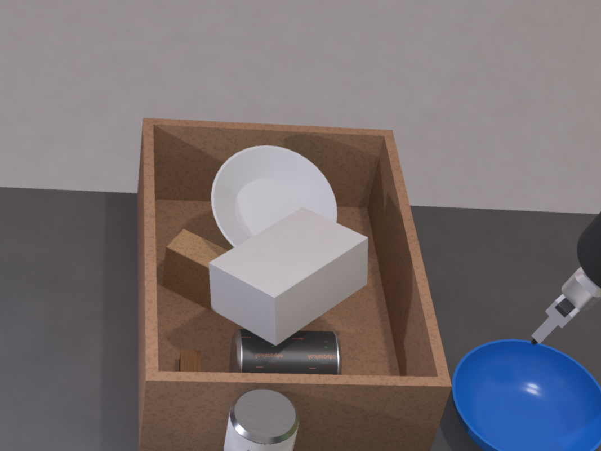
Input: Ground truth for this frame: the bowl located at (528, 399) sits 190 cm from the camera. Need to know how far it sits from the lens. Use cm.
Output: 190 cm.
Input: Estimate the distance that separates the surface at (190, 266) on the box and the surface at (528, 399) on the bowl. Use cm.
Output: 53.1 cm.
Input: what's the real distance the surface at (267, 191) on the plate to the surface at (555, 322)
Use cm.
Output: 65.8 cm.
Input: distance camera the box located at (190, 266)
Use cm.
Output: 190.8 cm.
